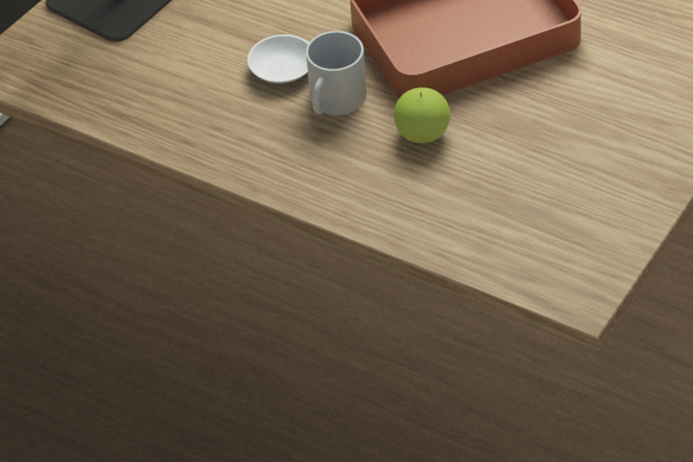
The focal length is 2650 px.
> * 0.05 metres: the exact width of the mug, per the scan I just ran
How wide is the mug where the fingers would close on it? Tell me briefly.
0.05 metres
